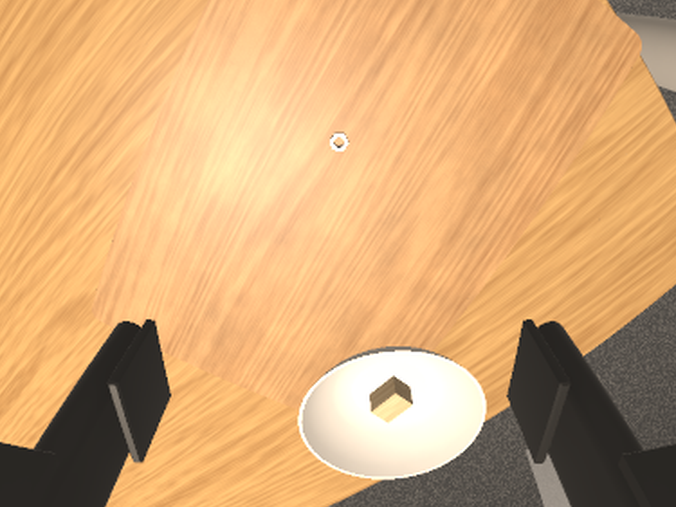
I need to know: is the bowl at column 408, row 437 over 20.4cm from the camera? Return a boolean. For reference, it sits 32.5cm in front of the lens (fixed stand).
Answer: True
